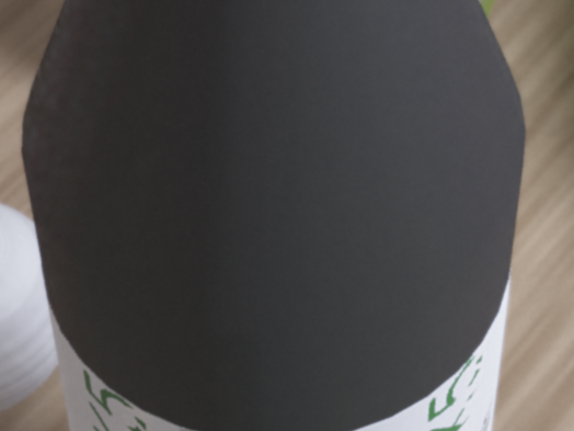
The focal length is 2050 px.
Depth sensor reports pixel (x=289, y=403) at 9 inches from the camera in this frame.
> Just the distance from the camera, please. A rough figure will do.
9 inches
